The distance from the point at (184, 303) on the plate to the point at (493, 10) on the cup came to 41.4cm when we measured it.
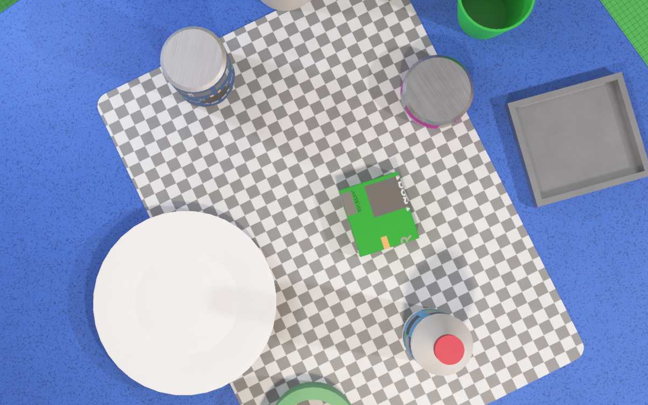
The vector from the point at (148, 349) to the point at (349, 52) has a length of 34.6cm.
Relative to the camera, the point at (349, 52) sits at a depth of 89.4cm.
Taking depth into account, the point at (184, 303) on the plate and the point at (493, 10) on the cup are 41.4cm apart.
